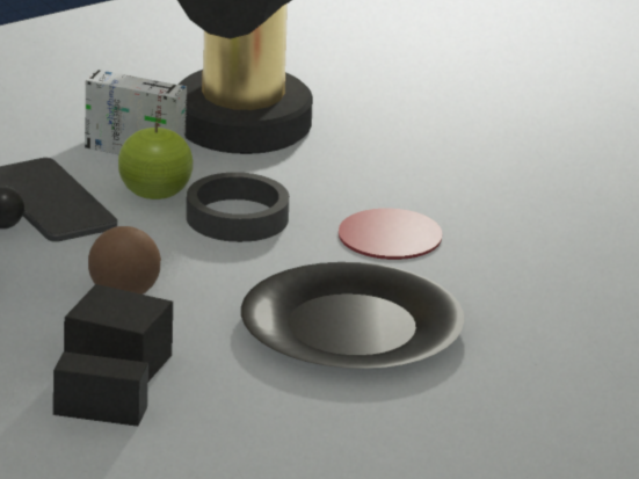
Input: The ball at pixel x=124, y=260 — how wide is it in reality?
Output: 0.2 ft
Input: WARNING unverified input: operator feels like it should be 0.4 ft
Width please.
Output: 0.2 ft
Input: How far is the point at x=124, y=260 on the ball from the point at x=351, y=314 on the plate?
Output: 0.7 ft
